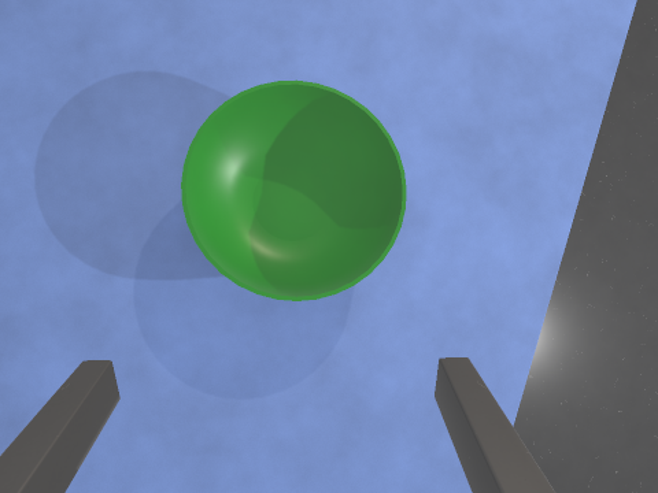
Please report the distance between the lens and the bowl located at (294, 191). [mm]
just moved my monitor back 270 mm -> 337 mm
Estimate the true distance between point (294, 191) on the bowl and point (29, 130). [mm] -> 210 mm
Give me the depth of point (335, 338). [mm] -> 333 mm
